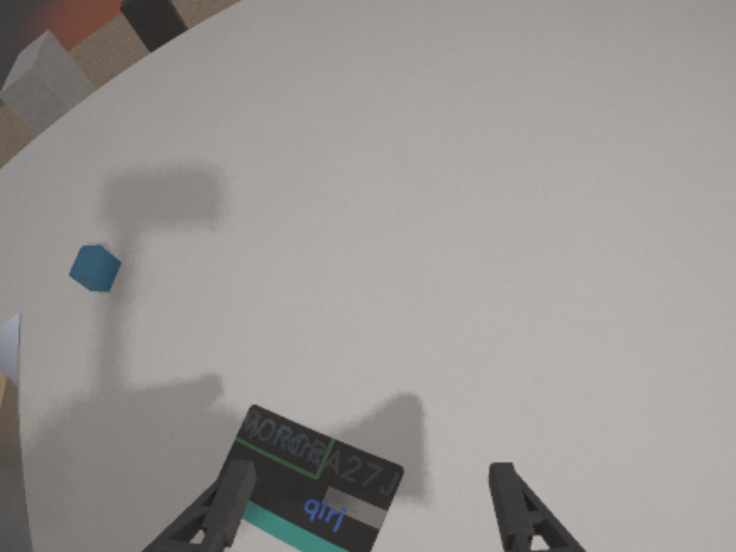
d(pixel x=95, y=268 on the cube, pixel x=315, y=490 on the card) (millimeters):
215
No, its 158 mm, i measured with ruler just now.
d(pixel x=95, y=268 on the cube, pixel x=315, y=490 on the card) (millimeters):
158
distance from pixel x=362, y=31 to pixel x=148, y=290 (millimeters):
199
